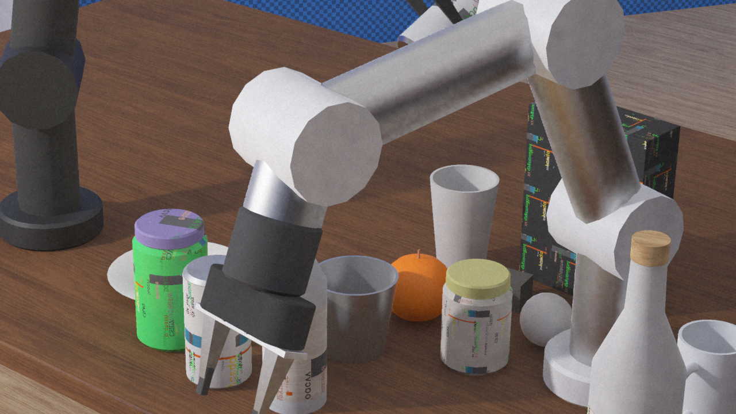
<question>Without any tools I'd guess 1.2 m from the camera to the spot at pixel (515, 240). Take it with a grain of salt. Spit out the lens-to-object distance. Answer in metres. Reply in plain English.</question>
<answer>It's about 1.96 m away.</answer>
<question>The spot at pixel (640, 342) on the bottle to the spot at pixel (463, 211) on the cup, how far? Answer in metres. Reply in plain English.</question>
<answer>I get 0.56 m.</answer>
